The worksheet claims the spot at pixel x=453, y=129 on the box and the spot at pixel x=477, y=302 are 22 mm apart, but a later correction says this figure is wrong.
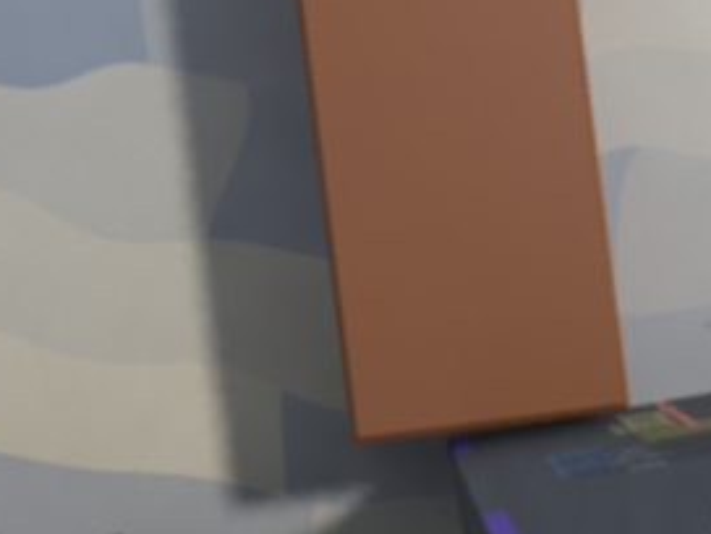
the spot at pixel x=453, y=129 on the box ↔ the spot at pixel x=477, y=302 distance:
19 mm
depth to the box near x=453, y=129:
362 mm
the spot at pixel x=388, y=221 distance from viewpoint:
362 mm
